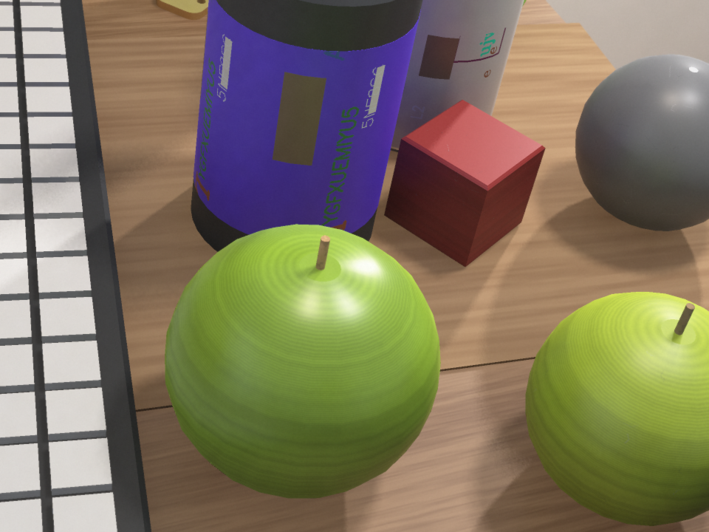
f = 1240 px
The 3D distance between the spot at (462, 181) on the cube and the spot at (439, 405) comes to 8.1 cm.
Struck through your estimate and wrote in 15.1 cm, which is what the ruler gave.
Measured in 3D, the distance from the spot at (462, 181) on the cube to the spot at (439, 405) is 15.1 cm.
